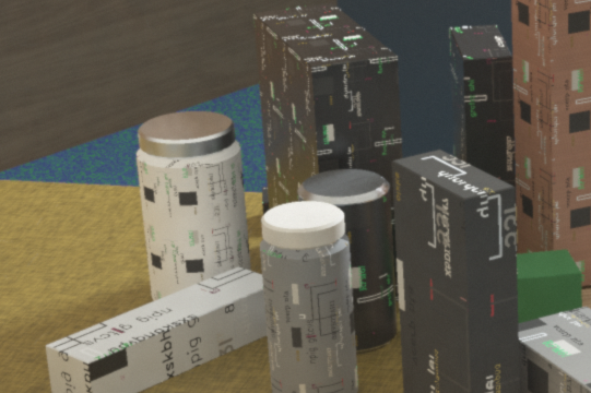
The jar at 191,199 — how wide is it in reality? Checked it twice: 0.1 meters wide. 0.1 meters
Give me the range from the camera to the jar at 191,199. about 1.97 meters
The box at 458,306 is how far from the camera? about 1.65 meters
